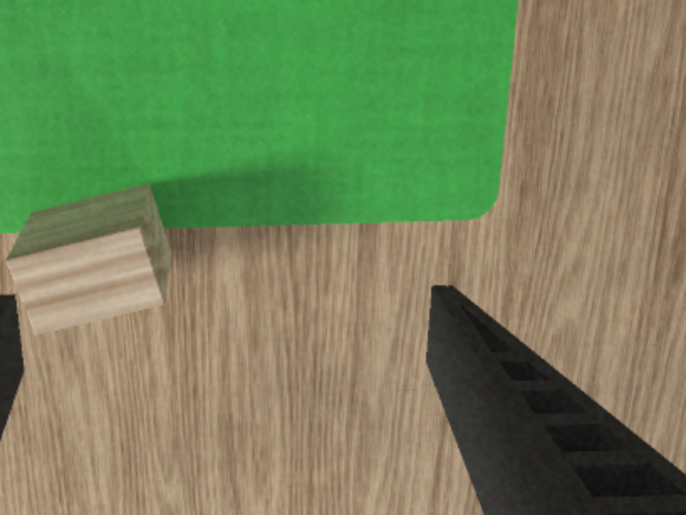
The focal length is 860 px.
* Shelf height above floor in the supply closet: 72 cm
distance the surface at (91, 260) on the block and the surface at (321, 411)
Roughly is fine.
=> About 12 cm
